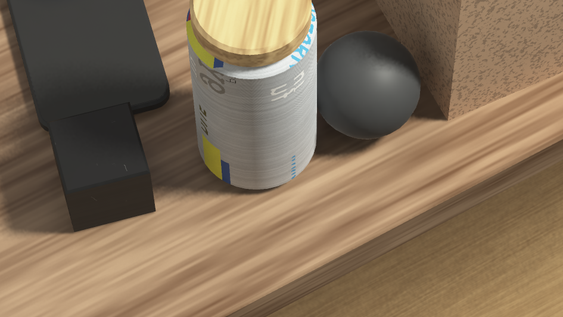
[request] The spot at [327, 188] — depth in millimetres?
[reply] 1095 millimeters
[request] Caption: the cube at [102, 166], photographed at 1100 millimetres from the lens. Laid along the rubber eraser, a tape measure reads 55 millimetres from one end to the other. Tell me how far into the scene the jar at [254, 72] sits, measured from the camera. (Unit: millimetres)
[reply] 1035 millimeters
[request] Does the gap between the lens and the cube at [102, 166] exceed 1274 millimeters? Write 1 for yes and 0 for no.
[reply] 0
